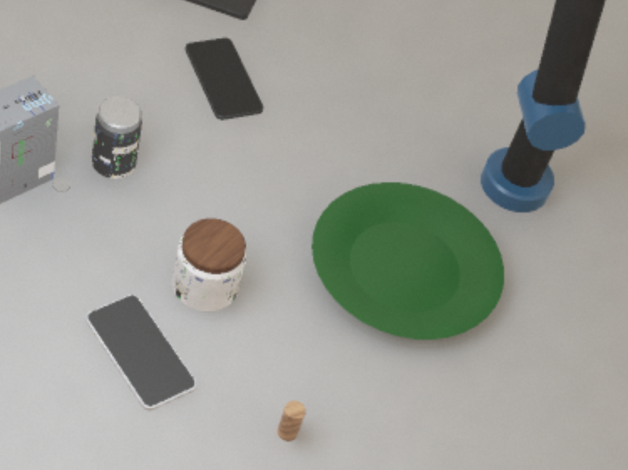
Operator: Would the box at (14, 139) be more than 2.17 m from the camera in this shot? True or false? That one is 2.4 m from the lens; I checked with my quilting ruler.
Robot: true
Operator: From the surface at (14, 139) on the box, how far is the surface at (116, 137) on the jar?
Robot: 0.19 m
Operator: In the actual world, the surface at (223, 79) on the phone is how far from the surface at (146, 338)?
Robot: Straight line: 0.64 m.
